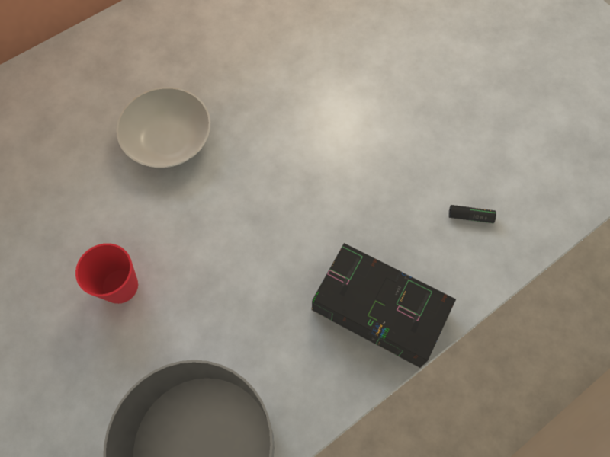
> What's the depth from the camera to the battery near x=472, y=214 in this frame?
91.9 cm
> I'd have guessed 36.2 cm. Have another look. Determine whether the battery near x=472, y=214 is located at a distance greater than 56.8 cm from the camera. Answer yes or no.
Yes
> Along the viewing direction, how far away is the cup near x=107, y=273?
88.9 cm
